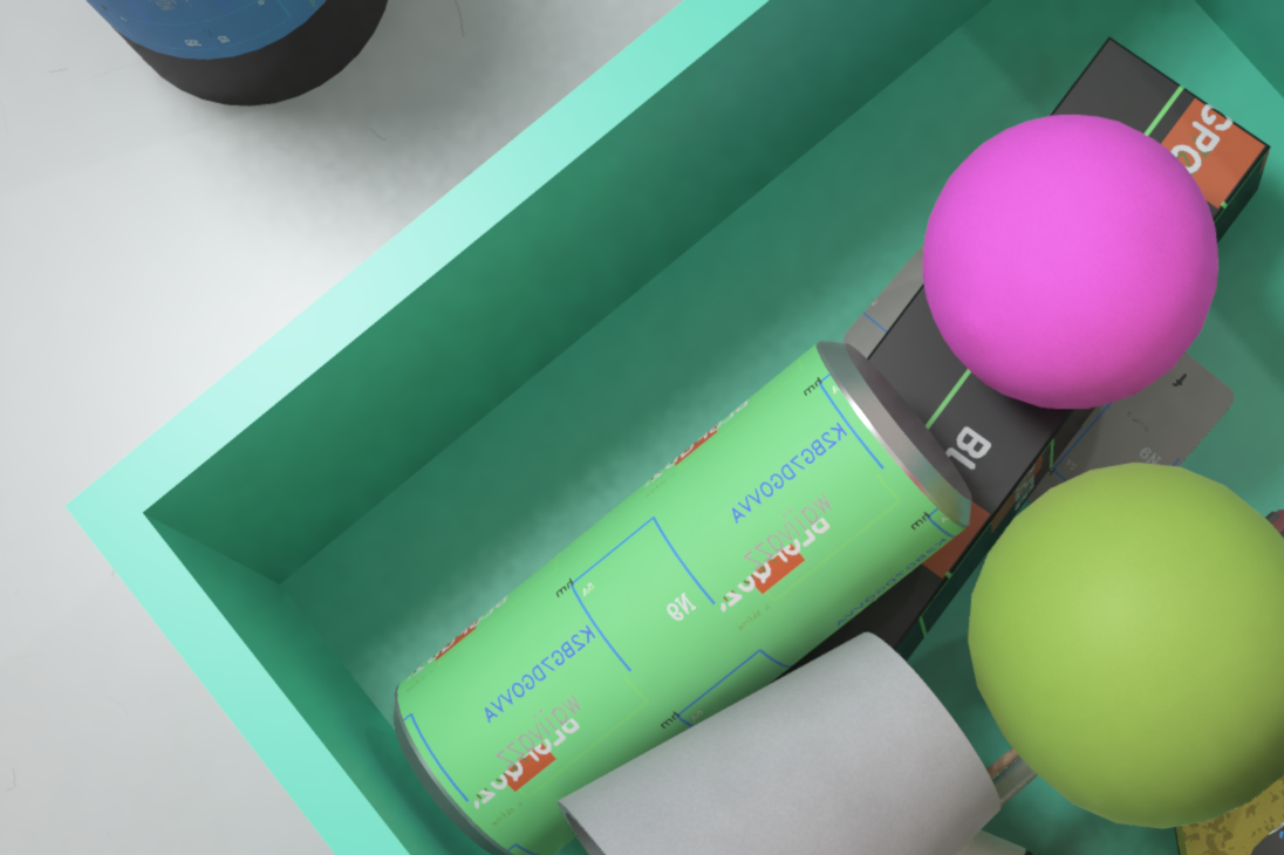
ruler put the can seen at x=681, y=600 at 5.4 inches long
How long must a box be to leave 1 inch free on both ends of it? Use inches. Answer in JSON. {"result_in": 7.4}
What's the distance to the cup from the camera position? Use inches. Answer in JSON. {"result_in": 23.7}
